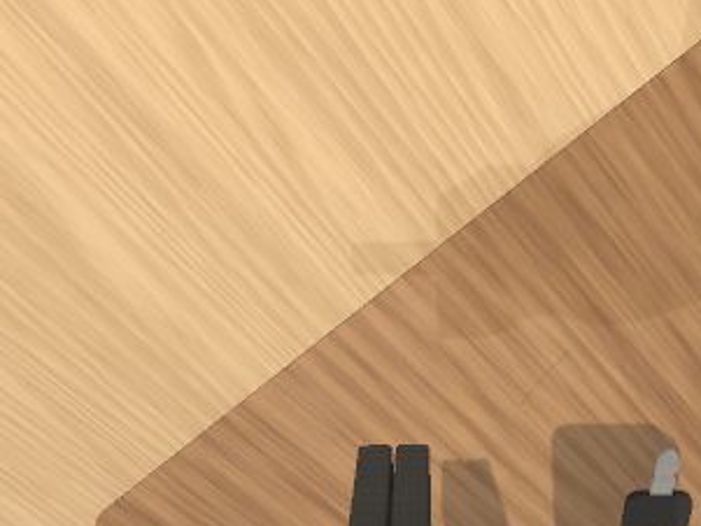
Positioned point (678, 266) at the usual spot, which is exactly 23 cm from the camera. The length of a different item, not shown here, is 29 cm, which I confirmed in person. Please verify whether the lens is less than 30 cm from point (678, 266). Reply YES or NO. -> YES
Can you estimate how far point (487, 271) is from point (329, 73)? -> The vector from point (329, 73) to point (487, 271) has a length of 7 cm.
